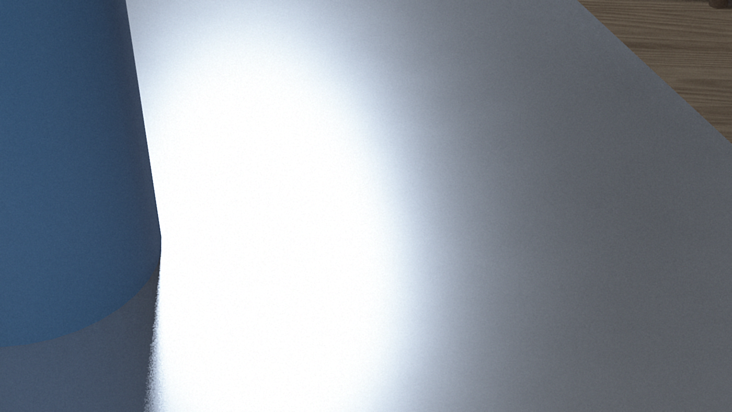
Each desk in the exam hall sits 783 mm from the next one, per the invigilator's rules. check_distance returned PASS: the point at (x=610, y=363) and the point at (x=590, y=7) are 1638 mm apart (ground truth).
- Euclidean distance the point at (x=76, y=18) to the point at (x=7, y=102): 24 mm
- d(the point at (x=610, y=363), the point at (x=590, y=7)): 1638 mm
